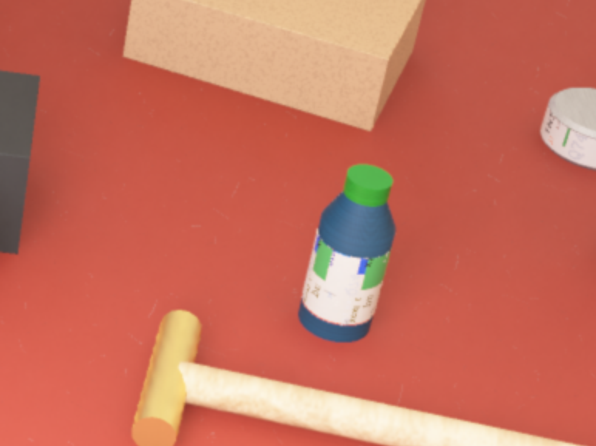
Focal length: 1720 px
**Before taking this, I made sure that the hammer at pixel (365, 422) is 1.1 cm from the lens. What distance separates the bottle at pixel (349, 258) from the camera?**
1.113 m

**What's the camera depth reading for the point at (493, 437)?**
1.057 m

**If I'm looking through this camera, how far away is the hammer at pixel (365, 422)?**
That 1.1 cm doesn't fit this picture. I'd estimate 1.053 m.

